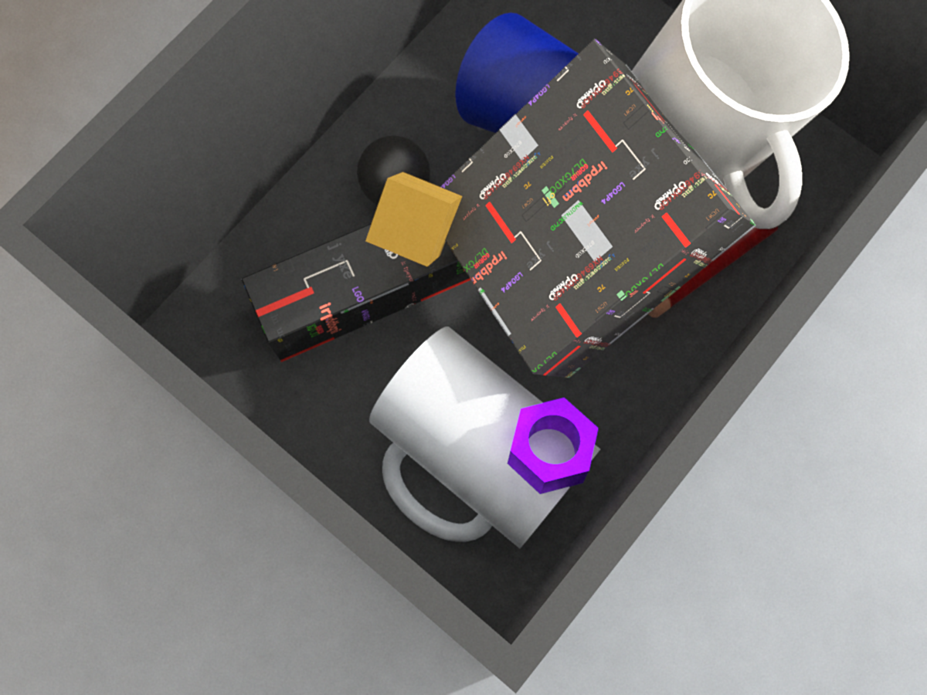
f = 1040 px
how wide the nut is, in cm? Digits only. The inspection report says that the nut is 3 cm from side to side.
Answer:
3
